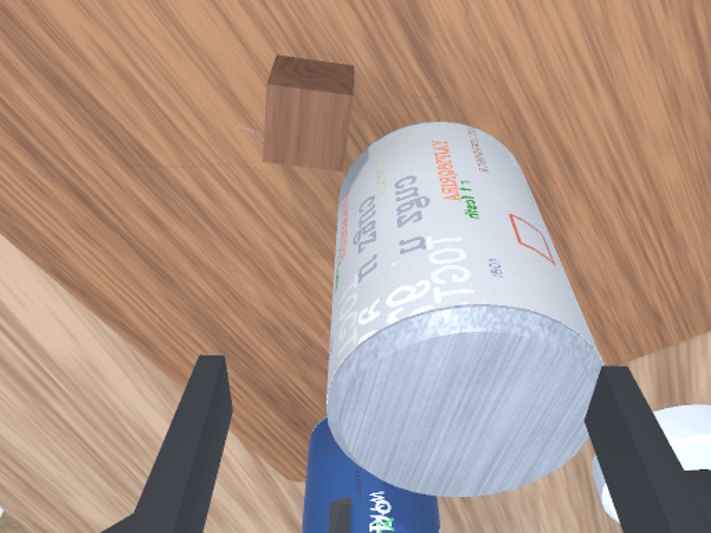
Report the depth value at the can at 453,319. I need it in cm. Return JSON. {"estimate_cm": 14.4}
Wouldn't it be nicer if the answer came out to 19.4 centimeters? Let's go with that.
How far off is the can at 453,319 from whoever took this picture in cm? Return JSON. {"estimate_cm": 14.4}
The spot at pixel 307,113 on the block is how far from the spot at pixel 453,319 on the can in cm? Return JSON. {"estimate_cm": 9.1}
